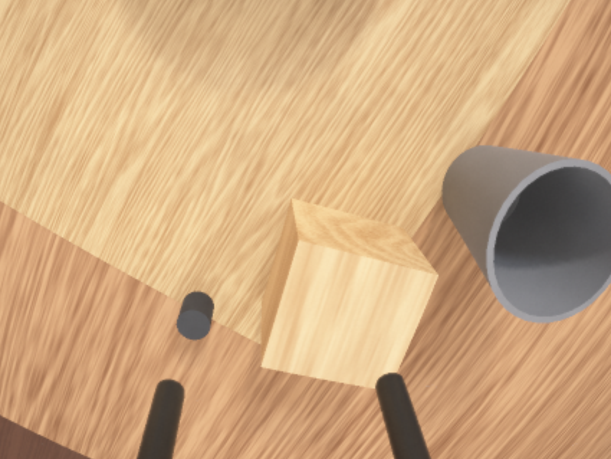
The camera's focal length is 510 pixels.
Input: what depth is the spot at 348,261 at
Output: 20.6 cm.
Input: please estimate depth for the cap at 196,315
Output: 25.3 cm.
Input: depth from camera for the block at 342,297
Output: 21.1 cm.
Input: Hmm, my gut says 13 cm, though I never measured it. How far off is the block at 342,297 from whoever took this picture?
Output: 21.1 cm.
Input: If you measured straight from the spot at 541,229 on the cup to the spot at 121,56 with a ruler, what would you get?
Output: 22.9 cm.
